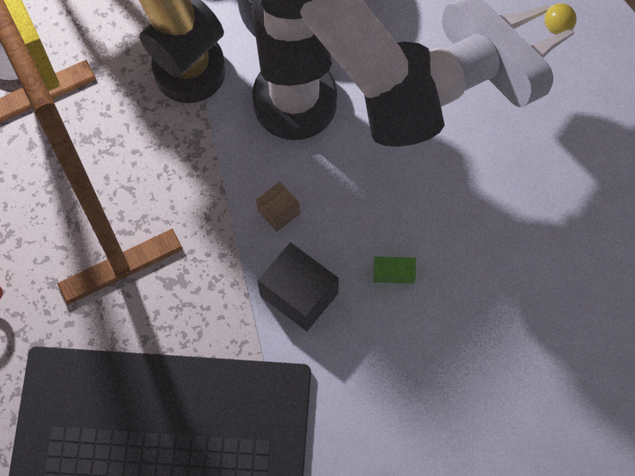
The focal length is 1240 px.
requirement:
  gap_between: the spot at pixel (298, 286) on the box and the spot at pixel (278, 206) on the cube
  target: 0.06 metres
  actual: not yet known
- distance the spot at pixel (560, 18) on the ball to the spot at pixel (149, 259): 0.59 metres
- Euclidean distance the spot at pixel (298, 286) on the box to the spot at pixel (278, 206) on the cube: 0.12 metres
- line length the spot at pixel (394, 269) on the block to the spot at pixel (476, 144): 0.22 metres
